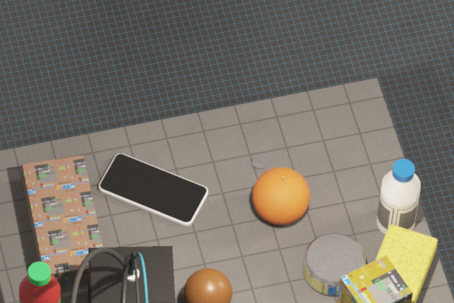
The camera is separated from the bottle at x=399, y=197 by 4.67 metres.
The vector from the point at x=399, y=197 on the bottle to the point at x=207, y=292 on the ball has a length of 0.3 metres.
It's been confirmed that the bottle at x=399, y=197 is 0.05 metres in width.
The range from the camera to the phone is 4.52 metres.
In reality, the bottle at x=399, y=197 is 0.05 metres wide.
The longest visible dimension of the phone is 0.13 metres.
